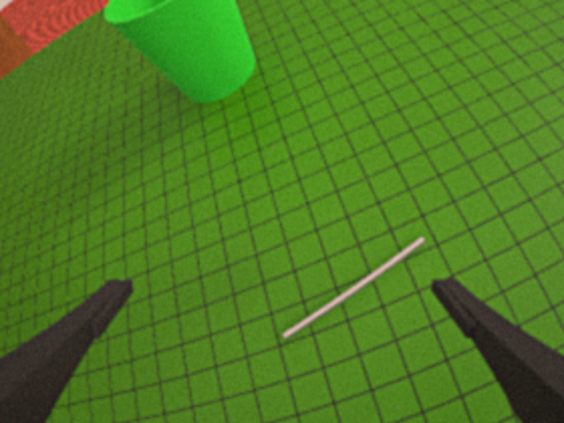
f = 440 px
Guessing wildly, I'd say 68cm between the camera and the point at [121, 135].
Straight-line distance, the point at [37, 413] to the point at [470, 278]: 16cm.
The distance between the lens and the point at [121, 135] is 31cm.
